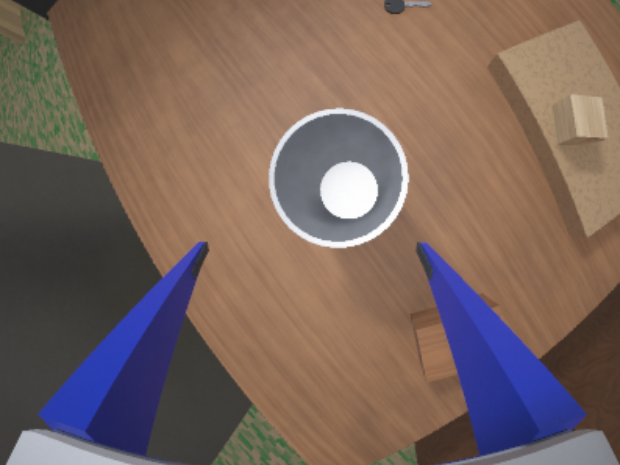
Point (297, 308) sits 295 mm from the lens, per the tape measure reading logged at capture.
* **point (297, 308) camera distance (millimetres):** 295
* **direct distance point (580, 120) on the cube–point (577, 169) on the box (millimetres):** 48
